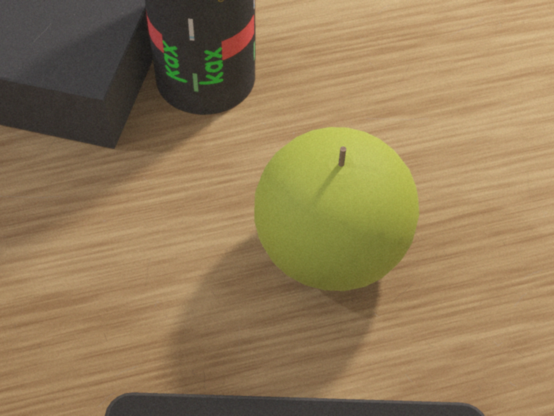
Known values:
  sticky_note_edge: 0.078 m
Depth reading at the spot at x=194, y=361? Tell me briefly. 0.405 m from the camera.
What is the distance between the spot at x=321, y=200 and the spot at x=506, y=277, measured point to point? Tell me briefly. 0.106 m
